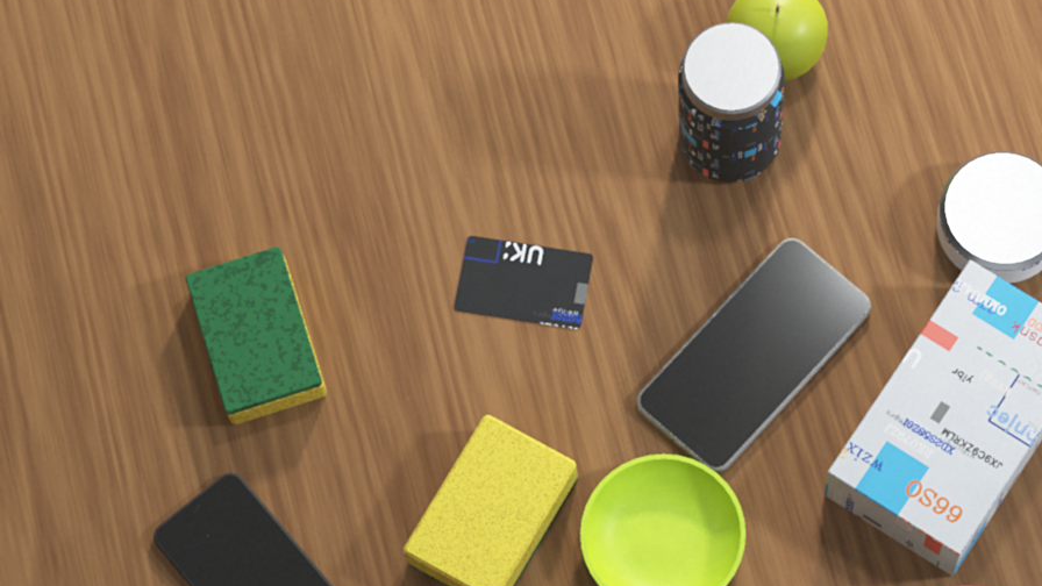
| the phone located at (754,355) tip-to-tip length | 0.16 m |
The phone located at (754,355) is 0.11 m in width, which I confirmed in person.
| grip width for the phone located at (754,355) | 0.11 m |
